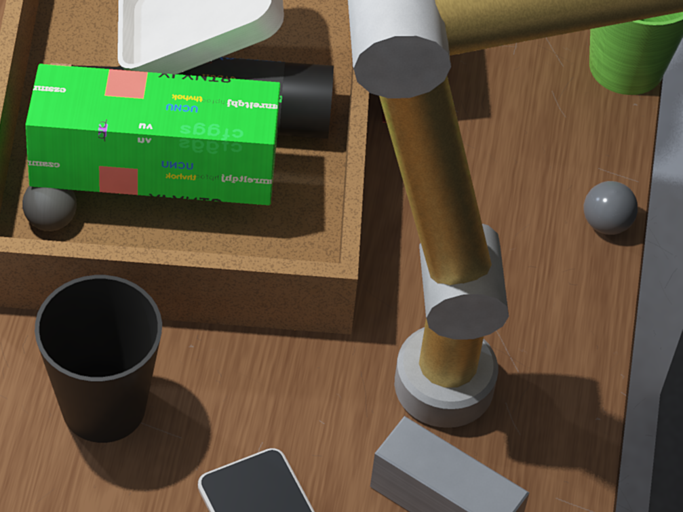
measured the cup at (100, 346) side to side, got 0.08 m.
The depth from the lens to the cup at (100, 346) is 1.47 m.
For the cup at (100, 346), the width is 0.08 m.
